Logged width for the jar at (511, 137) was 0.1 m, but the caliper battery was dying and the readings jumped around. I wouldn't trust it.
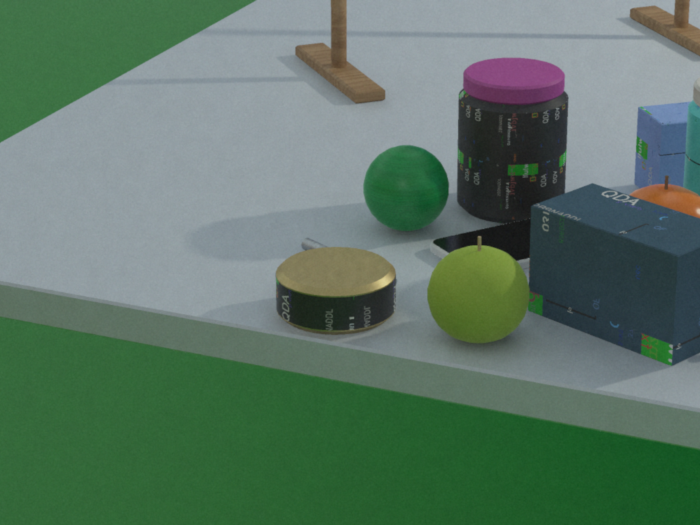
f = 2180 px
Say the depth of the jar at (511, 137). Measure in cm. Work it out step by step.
Physical size ≈ 8.4 cm
Edge pixels: (458, 138), (566, 142)
Size in the image = sqrt((566 - 458)^2 + (142 - 138)^2) = 108 px
Distance from the camera = focal length * physical size / size in the image = 2180 * 8.4 / 108 = 169.6 cm
